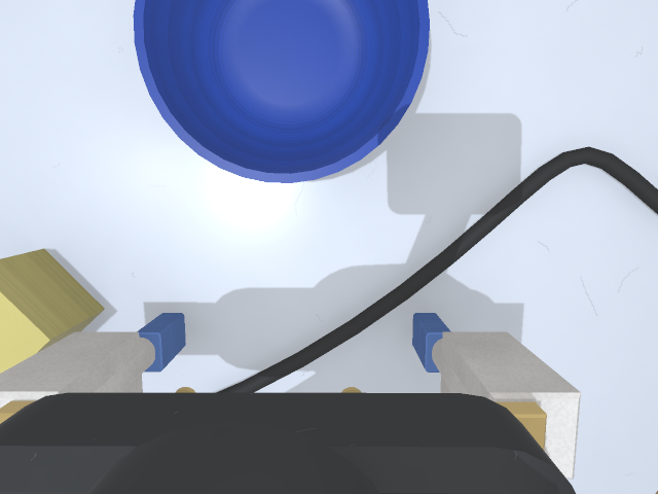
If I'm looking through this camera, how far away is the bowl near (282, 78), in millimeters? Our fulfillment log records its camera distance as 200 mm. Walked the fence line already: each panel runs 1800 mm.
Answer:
Depth: 200 mm.
